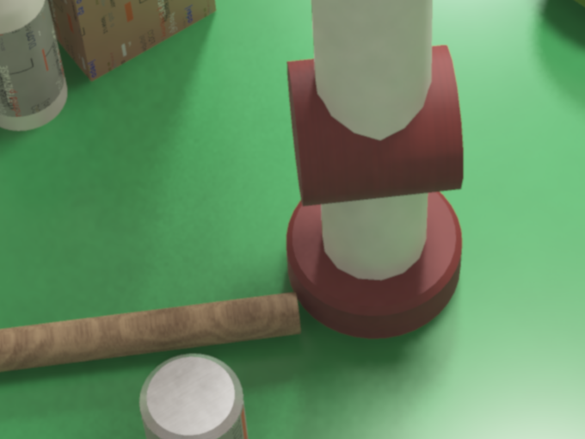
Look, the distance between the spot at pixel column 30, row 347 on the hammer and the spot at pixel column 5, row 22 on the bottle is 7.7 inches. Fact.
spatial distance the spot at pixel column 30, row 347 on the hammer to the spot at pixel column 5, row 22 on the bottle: 7.7 inches
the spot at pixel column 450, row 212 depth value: 46 inches
